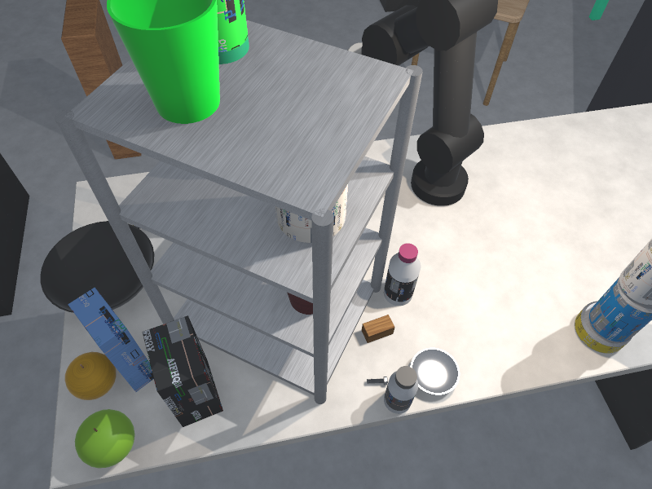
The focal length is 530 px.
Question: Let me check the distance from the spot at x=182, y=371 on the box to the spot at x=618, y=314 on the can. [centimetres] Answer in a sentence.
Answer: That's roughly 65 cm.

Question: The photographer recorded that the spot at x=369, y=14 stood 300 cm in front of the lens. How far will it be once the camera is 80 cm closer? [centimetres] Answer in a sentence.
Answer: It works out to 220 cm.

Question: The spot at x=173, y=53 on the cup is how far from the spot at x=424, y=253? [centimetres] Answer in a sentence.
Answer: I get 66.9 cm.

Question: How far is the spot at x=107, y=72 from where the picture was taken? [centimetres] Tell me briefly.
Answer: 196.9 cm.

